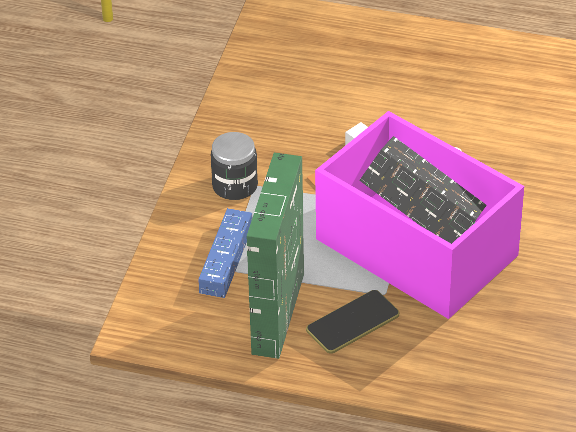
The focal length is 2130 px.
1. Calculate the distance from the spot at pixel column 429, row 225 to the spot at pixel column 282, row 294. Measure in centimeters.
31
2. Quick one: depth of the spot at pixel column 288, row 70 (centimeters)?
413
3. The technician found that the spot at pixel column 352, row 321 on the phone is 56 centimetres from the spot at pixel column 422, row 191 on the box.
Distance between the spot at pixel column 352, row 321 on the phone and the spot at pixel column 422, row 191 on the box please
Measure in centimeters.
56
